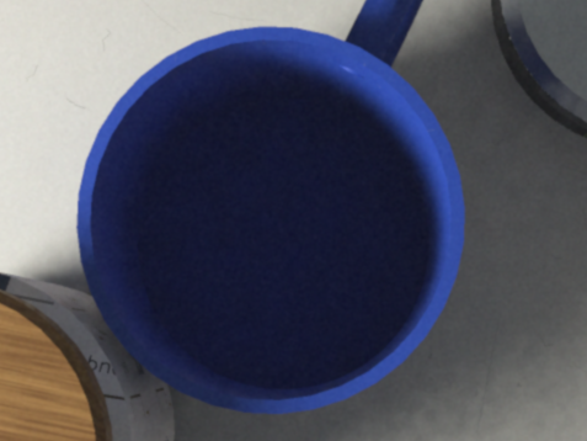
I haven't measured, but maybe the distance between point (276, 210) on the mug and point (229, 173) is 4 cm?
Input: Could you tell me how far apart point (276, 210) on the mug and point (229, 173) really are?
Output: I get 1.6 cm.
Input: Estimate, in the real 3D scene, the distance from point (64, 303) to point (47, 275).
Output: It's about 10.9 cm.
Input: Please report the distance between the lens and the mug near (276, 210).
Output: Approximately 53.8 cm.
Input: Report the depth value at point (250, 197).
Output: It's about 53.8 cm away.
